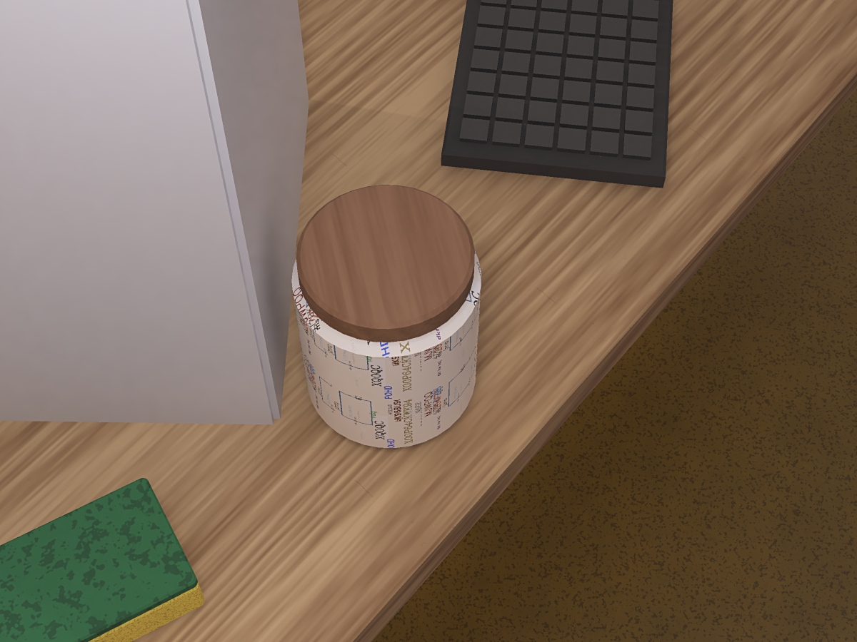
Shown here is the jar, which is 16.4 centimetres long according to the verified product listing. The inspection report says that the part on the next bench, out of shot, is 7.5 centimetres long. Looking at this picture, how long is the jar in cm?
16.4 centimetres.
